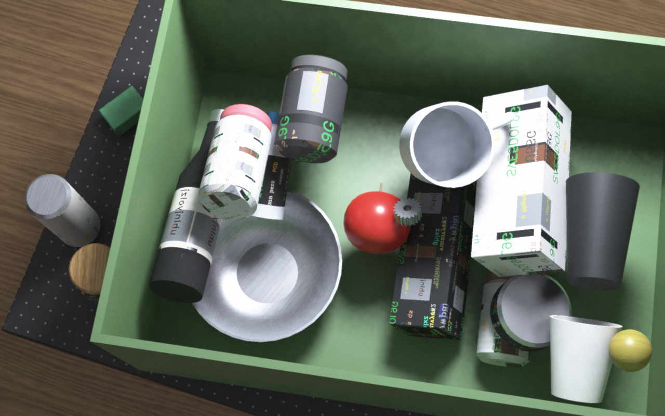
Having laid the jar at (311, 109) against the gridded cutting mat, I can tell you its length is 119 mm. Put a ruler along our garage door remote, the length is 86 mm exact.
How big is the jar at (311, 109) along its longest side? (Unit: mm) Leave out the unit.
119
